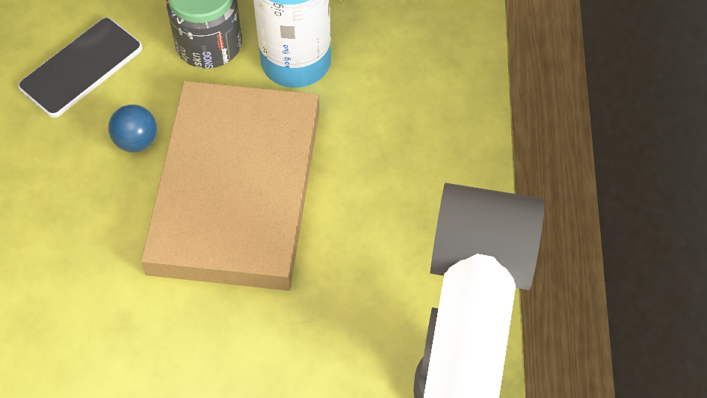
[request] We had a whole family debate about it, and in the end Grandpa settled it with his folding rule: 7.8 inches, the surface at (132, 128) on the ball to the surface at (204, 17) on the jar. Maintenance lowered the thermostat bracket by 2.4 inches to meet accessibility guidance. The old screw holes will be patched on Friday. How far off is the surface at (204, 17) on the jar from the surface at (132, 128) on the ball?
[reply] I get 7.8 inches.
